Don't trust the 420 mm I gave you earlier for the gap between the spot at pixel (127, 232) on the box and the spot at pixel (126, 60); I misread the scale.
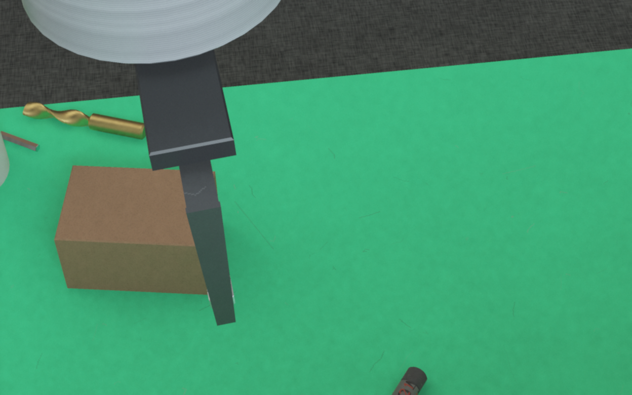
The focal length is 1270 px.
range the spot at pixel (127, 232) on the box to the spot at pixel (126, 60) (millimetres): 473
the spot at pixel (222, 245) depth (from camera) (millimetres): 302
